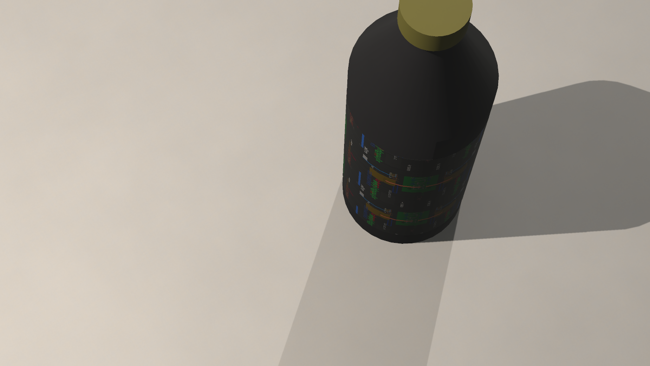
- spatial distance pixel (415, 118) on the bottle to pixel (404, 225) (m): 0.128
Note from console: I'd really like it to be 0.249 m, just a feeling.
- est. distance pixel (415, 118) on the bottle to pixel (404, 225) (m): 0.128
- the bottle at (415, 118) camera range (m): 0.522
